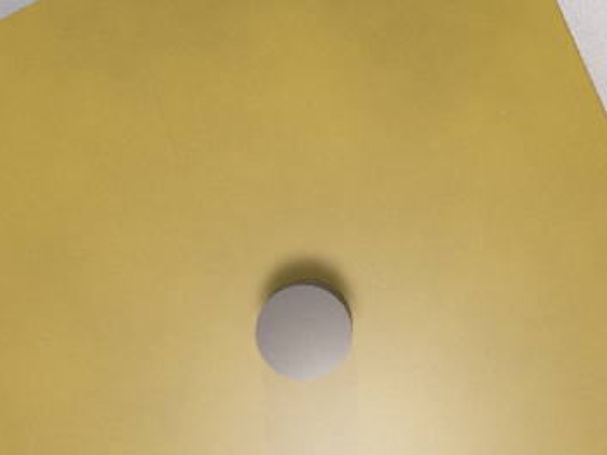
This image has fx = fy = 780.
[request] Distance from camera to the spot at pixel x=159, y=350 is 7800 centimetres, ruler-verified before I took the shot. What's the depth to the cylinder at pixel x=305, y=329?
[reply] 37 centimetres
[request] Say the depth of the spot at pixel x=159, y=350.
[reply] I think there's been a mix-up: it looks like 40 centimetres, not 7800 centimetres.
